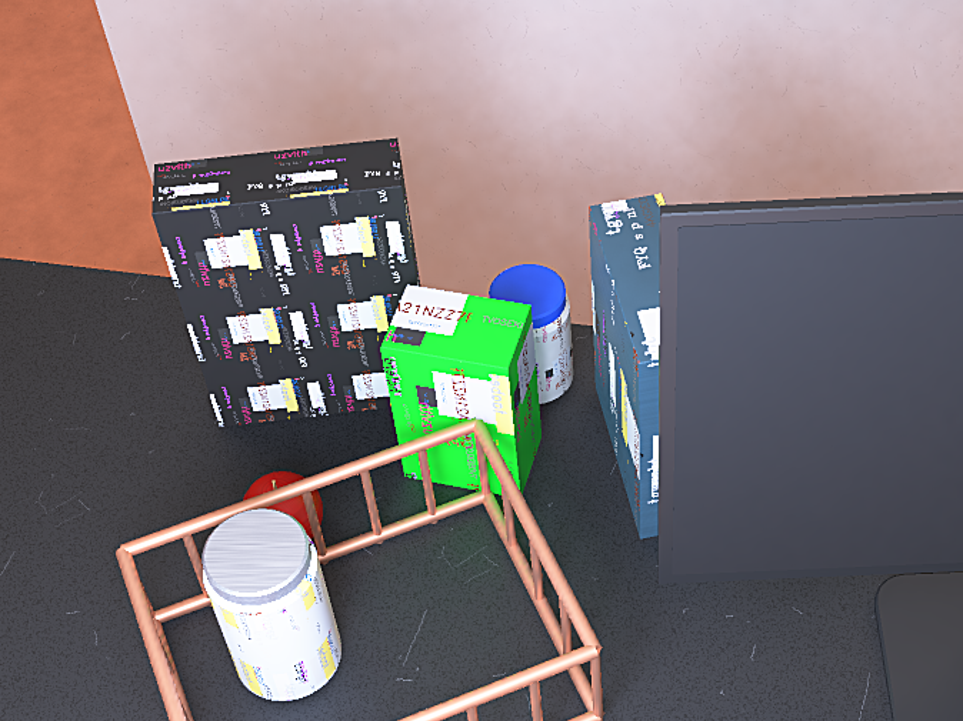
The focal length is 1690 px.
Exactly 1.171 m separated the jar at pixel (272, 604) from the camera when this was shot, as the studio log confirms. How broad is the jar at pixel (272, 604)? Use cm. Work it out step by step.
Distance from the camera = 117.1 cm, as given
Edge pixels: (220, 623), (325, 584)
Size in pixels = sqrt((325 - 220)**2 + (623 - 584)**2) = 112 px
Physical size = distance from the camera * size in pixels / focal length = 117.1 * 112 / 1690 = 7.8 cm
